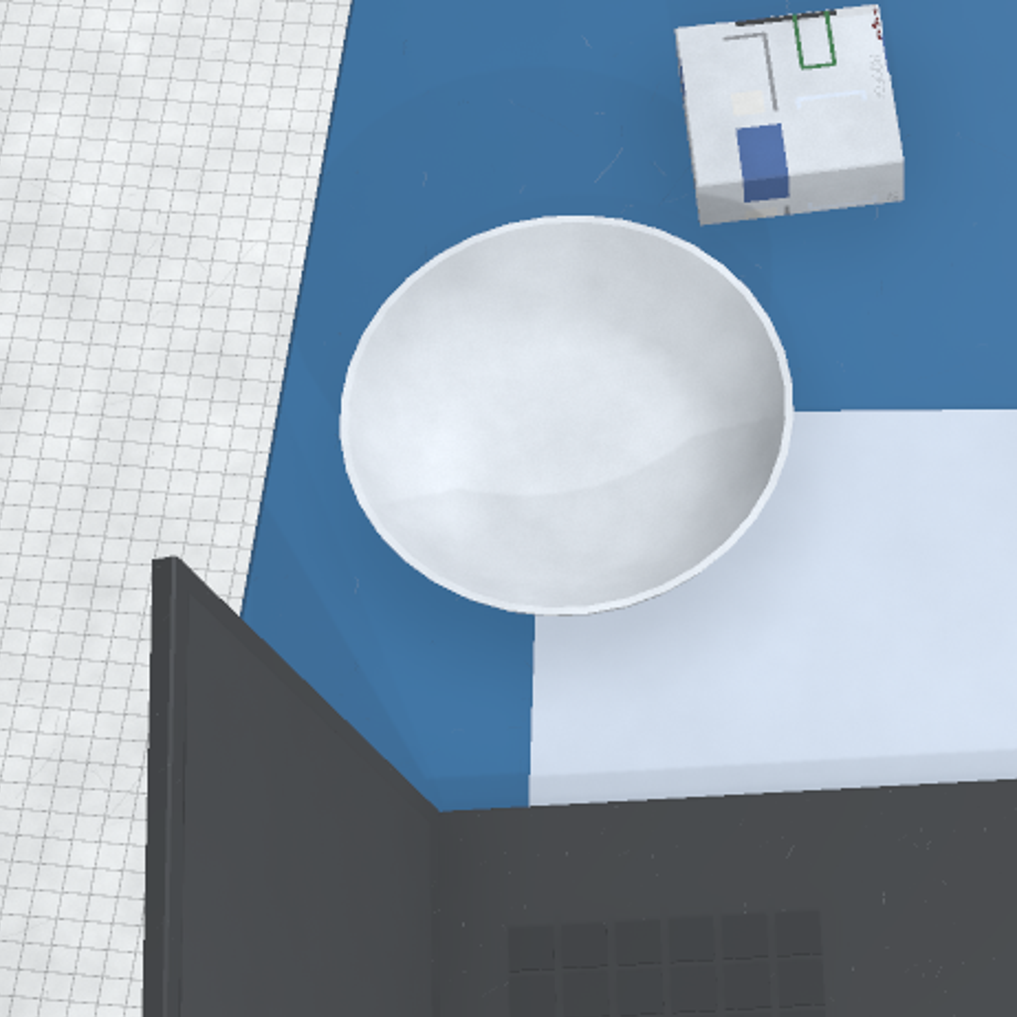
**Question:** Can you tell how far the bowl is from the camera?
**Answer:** ~1.34 metres

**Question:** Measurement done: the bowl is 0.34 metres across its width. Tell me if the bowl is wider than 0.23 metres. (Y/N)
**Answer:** Y

